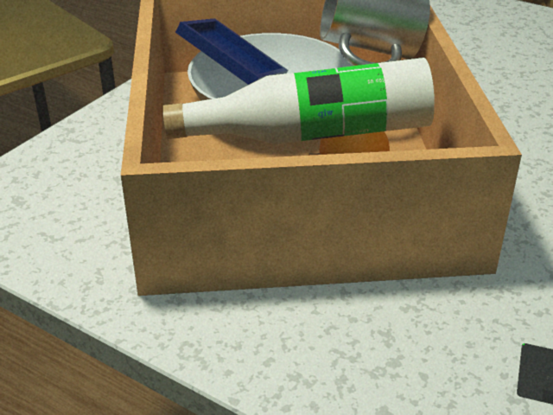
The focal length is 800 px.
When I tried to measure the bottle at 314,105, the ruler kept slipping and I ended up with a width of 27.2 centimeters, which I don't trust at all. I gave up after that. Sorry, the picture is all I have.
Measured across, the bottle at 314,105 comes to 5.9 centimeters.
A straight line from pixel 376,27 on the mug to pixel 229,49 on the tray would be 17.4 centimeters long.
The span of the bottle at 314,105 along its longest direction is 23.1 centimeters.
